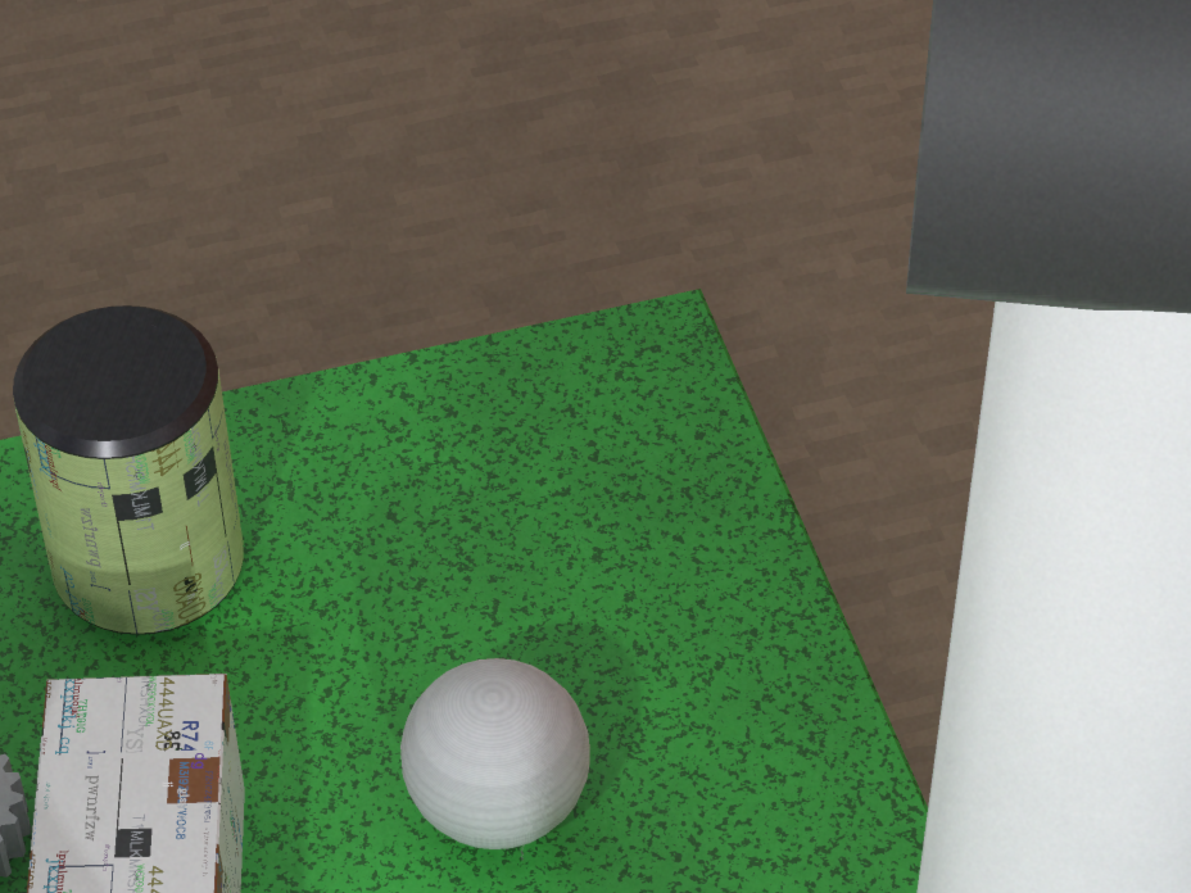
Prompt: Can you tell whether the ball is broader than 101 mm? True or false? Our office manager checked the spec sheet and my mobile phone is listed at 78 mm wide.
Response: false

